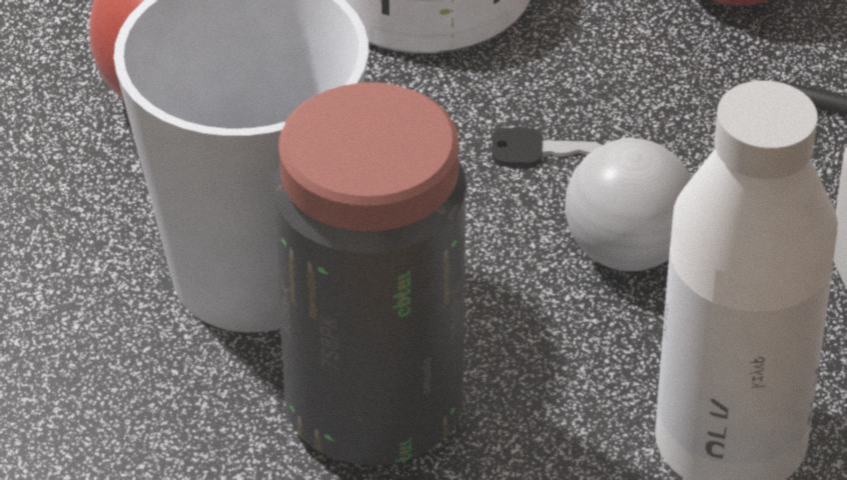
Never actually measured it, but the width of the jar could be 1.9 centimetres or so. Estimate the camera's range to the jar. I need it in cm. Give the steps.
Real size ≈ 6.0 cm
Opposite edges: (278, 273), (464, 273)
Size in the image = 464 - 278 = 186 px
Focal length ≈ 2870 px
Depth = focal length · real size / size in the image = 2870 · 6.0 / 186 = 92.6 cm
